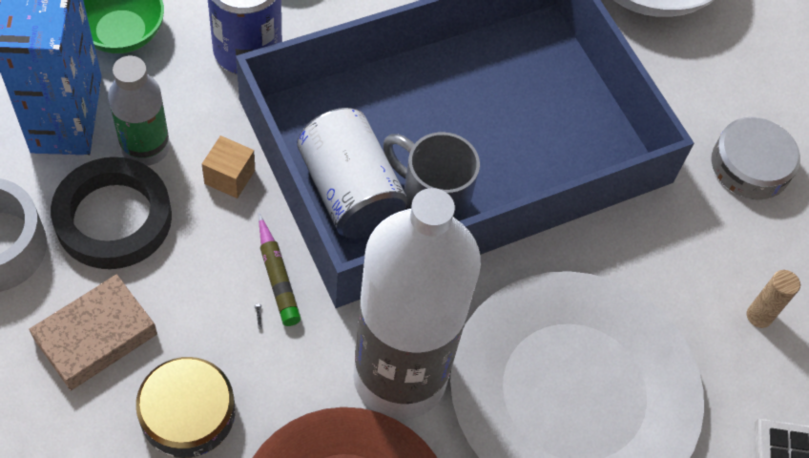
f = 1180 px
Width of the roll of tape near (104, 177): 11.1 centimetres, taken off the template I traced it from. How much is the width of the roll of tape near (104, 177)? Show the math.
Real span ≈ 11.1 cm (as stated)
There's nothing to calculate: the width is 11.1 cm.
